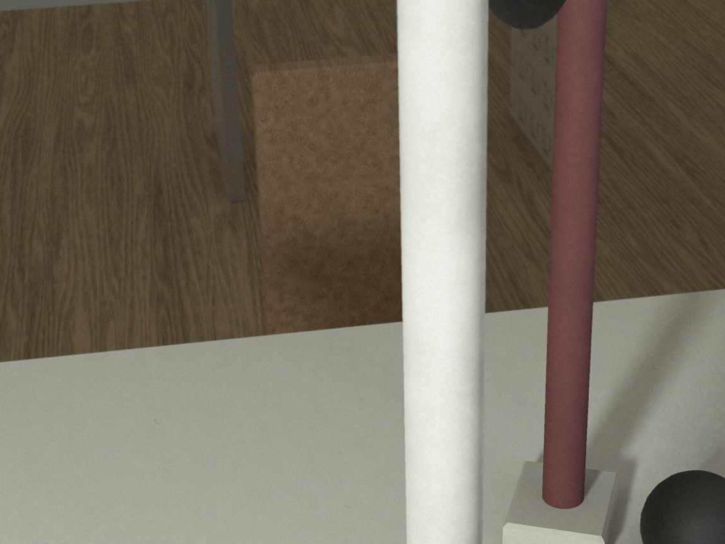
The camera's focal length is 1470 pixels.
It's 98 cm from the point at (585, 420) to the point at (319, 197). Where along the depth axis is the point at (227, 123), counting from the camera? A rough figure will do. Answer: That's 246 cm.
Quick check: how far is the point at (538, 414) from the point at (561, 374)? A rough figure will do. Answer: Straight line: 12 cm.
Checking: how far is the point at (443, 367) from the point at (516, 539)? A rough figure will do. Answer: I get 27 cm.
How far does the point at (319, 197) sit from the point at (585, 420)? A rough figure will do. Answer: The stated value is 98 cm.
